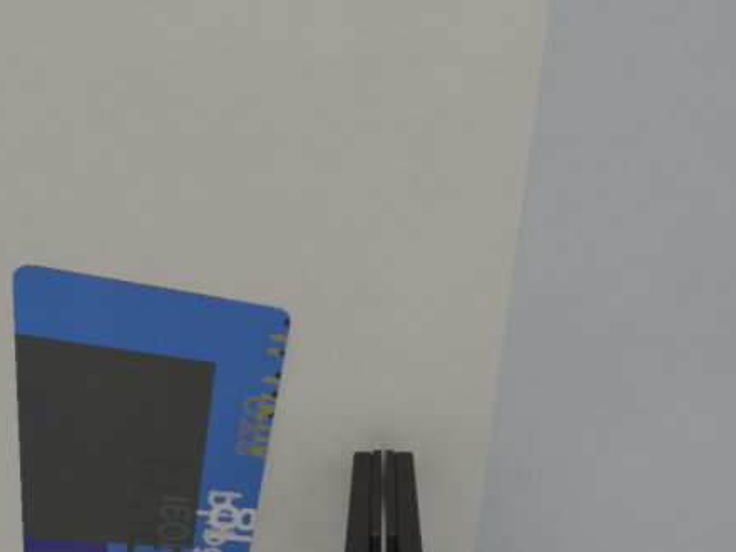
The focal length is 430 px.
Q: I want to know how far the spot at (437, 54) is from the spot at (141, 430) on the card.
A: 10.2 centimeters
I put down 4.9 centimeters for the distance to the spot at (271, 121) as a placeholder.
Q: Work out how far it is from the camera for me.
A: 8.2 centimeters
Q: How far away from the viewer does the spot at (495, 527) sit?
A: 11.9 centimeters
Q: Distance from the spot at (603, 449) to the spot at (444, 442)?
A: 4.5 centimeters
